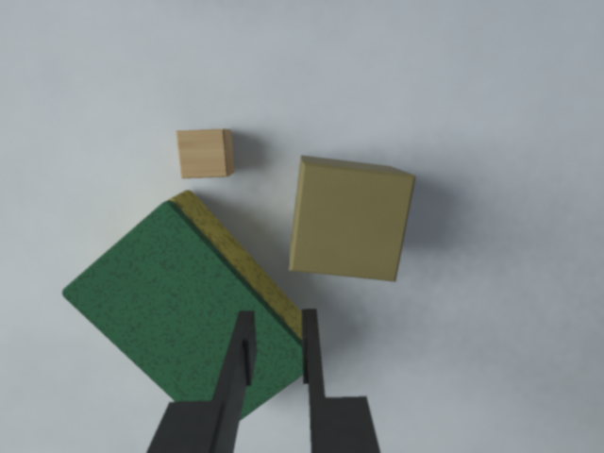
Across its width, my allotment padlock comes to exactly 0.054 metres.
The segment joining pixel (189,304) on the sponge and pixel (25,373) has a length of 0.133 metres.
